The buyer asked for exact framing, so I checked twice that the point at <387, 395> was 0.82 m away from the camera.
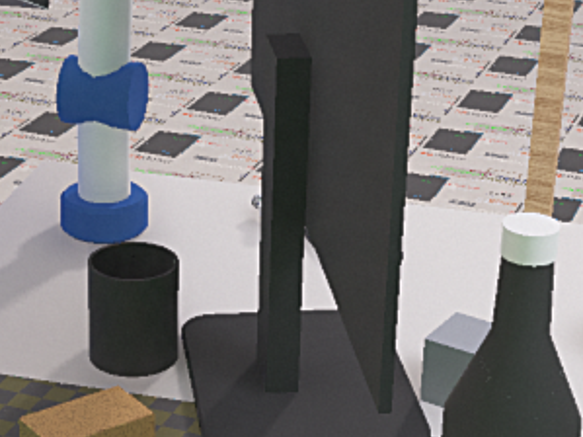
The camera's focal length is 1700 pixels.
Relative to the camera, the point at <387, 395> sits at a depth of 0.82 m.
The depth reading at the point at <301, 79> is 0.977 m.
